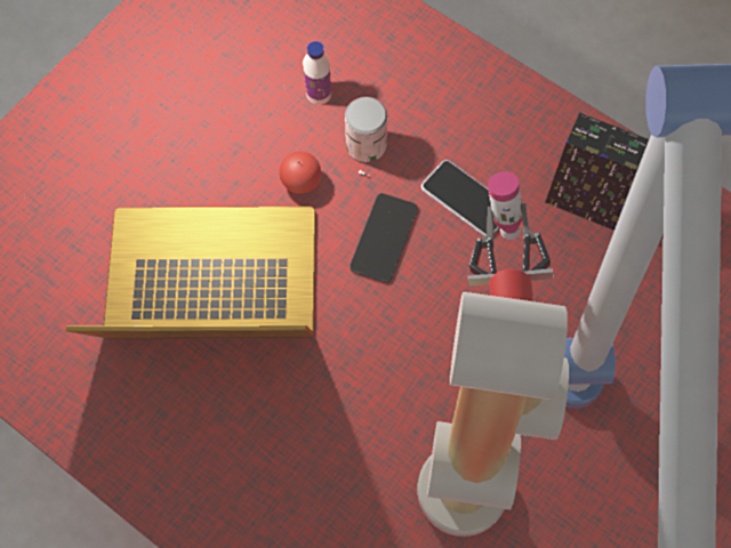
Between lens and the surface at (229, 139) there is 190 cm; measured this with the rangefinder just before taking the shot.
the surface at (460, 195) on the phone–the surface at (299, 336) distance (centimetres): 38.4
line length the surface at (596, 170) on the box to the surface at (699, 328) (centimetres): 68.2
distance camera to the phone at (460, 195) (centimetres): 184.7
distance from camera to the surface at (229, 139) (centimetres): 190
